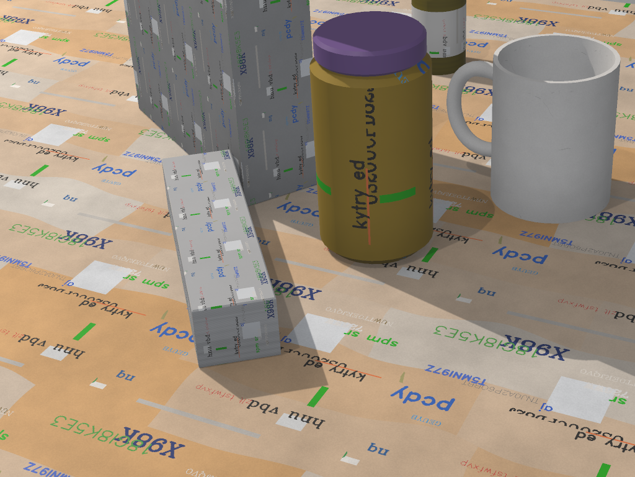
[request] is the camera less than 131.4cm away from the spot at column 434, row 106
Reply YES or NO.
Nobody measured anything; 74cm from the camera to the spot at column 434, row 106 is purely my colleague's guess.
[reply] YES.
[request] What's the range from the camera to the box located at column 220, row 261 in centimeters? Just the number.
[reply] 70.2
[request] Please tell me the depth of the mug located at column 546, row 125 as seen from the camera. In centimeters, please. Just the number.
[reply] 75.7
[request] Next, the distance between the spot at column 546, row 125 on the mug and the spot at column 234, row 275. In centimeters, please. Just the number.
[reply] 21.7
